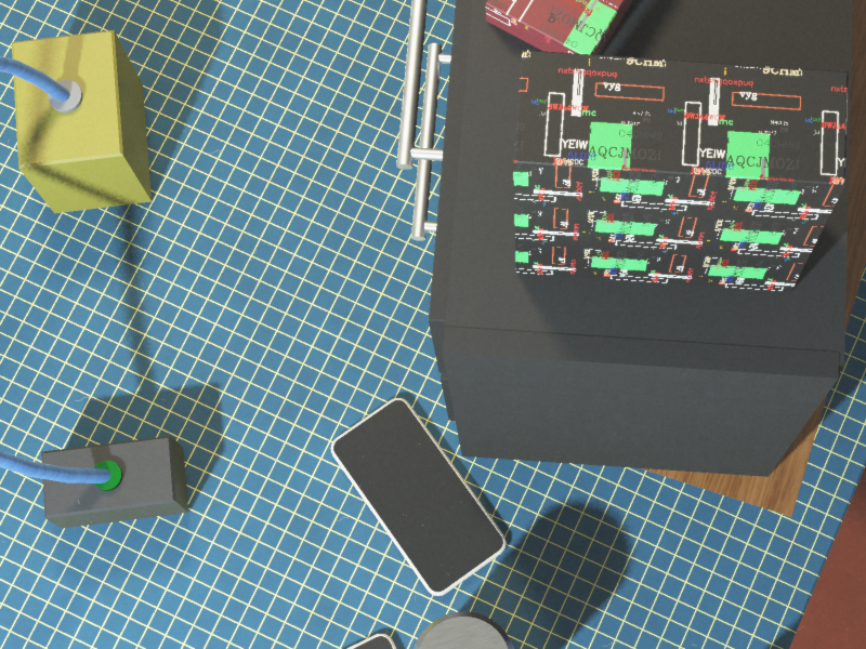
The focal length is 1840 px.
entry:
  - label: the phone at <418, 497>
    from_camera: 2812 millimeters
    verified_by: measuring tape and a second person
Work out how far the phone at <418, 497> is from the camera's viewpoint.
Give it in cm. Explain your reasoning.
Distance from the camera = 281.2 cm (as stated)
Answer: 281.2 cm
